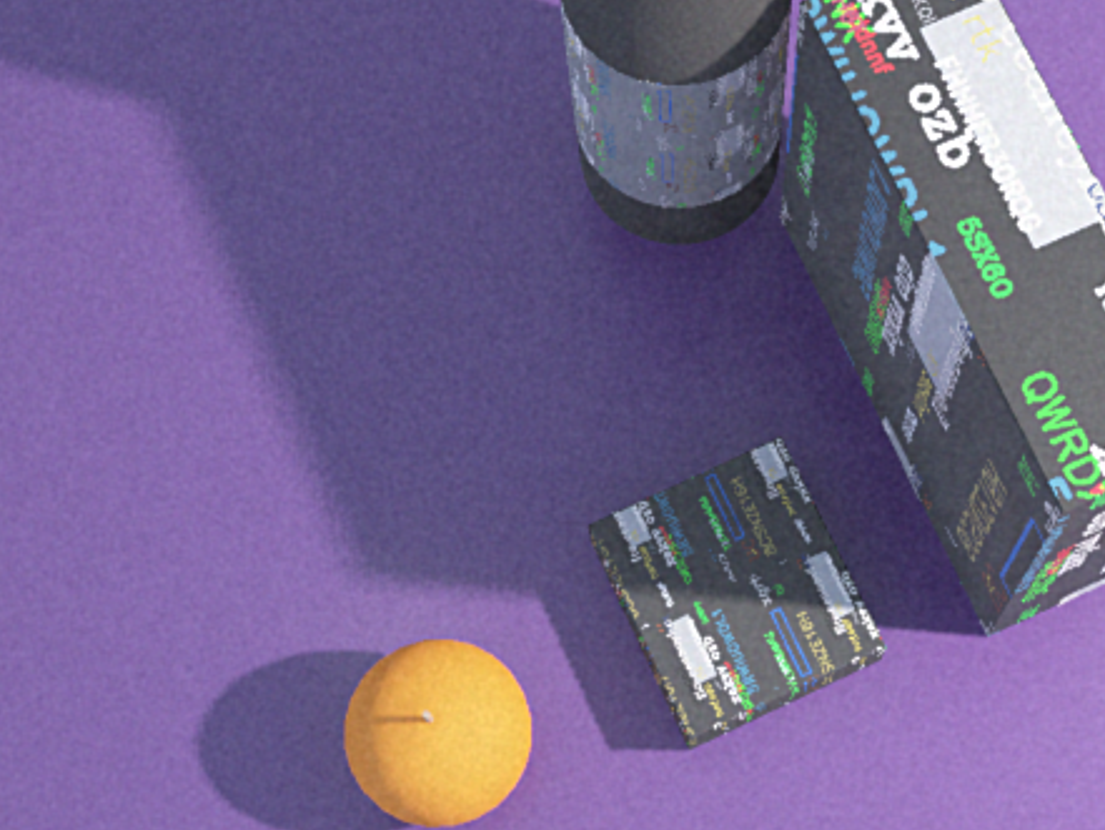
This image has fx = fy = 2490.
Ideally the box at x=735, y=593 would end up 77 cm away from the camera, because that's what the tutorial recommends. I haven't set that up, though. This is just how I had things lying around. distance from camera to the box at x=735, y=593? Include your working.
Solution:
True size ≈ 7.7 cm
Edges: (636, 638), (836, 544)
Apparent size = √((836 - 636)² + (638 - 544)²) = 221 px
Depth = focal length × true size / apparent size = 2490 × 7.7 / 221 = 86.8 cm
